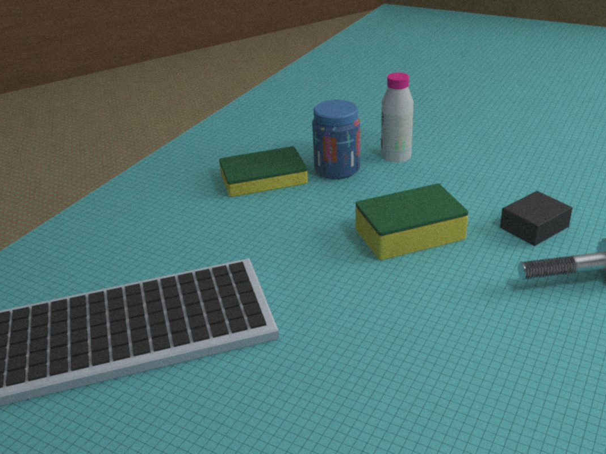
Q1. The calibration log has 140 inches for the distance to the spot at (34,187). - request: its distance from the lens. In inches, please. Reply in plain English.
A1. The scene depth at the spot at (34,187) is 140 inches.

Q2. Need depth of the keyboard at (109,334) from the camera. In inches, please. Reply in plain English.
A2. Along the camera's viewing axis, the keyboard at (109,334) is 35 inches out.

